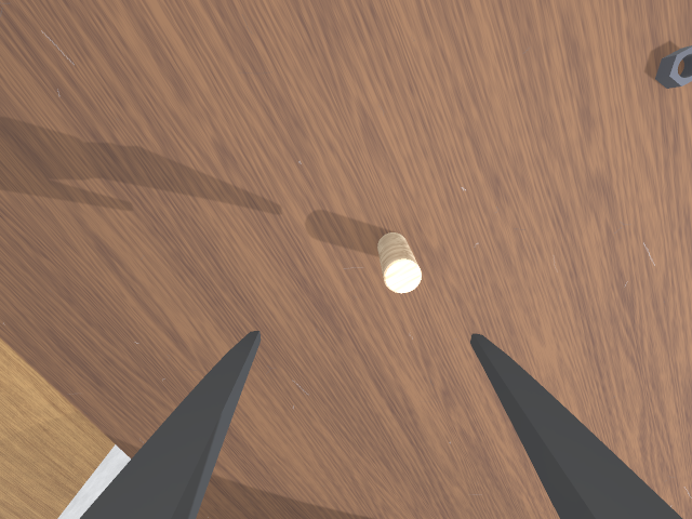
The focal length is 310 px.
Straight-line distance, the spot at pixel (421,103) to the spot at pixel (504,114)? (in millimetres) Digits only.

57

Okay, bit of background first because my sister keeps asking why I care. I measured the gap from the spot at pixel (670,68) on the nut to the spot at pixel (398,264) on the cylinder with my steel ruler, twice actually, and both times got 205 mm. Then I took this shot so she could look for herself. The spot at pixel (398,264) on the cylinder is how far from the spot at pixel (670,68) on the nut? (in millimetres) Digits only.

205

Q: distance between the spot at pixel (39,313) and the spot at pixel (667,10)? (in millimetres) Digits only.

521

